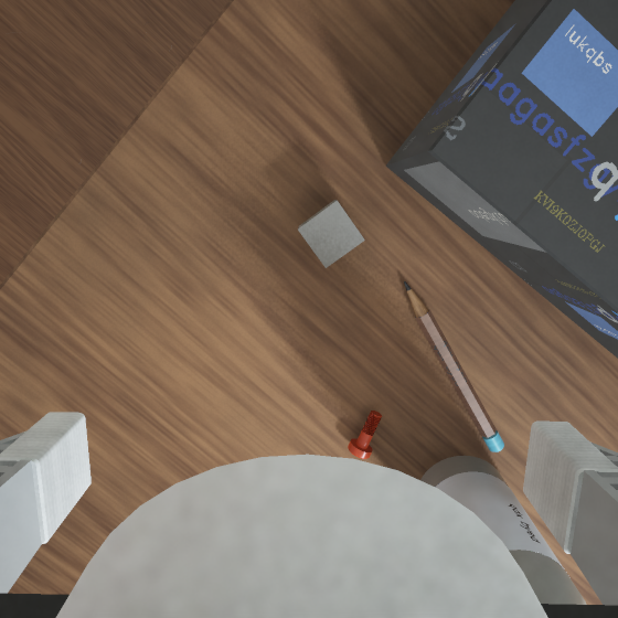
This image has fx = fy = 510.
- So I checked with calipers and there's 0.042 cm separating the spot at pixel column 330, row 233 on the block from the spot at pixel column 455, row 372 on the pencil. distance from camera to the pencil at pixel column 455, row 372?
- ~23 cm
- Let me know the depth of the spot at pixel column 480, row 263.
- ~23 cm
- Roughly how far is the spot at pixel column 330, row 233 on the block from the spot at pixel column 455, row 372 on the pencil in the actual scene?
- 0.042 cm can't be right. It looks like about 9 cm.
